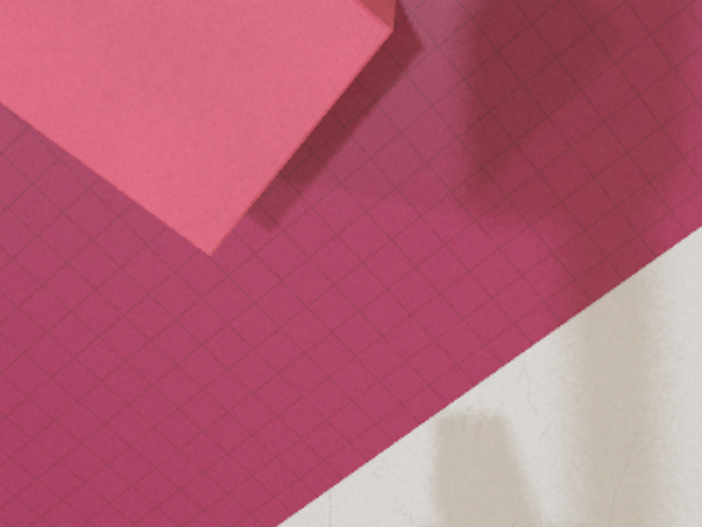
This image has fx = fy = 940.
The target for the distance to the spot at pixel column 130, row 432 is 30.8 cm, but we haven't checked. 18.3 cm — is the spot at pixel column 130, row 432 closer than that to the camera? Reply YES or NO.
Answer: NO.
